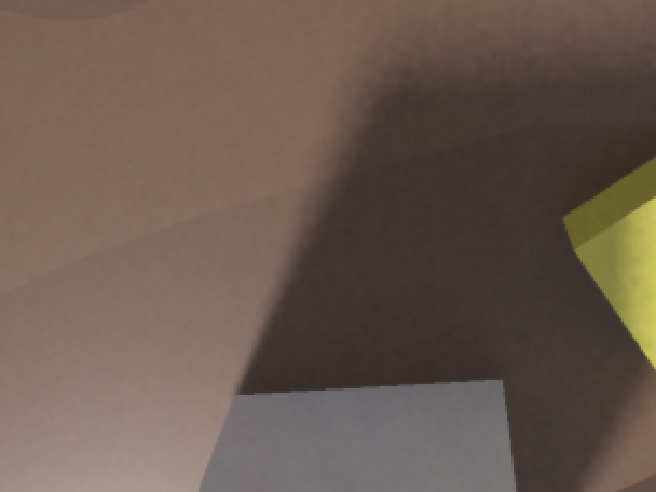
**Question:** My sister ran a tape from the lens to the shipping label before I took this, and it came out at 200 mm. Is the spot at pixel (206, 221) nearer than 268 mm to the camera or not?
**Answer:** Yes.

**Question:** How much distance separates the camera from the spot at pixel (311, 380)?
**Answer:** 225 mm.

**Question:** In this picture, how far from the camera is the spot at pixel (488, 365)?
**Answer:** 221 mm.

